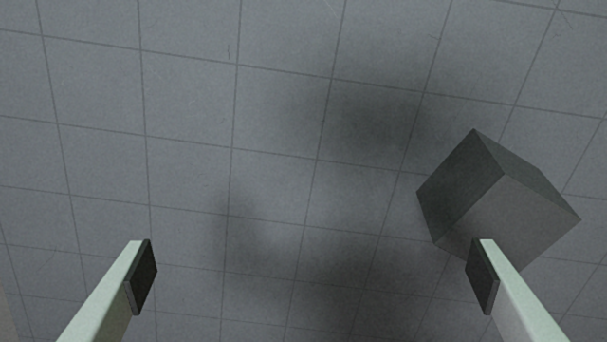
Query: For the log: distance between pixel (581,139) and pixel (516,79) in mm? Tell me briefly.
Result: The distance is about 59 mm.
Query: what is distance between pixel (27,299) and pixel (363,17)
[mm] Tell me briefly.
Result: Estimated: 330 mm.
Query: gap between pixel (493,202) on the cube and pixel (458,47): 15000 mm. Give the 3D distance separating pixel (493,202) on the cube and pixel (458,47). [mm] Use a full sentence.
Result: I think there's been a mix-up: it looks like 83 mm, not 15000 mm.
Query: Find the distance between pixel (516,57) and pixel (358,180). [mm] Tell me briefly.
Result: About 112 mm apart.
